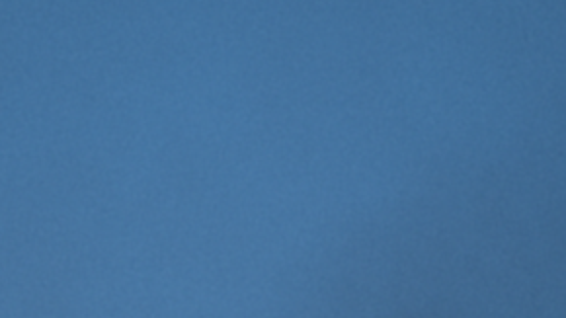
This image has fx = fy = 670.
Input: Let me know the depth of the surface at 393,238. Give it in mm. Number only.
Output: 158
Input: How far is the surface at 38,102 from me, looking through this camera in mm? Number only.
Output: 168
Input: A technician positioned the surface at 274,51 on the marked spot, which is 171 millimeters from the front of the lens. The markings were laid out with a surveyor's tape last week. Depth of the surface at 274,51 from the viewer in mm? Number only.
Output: 171
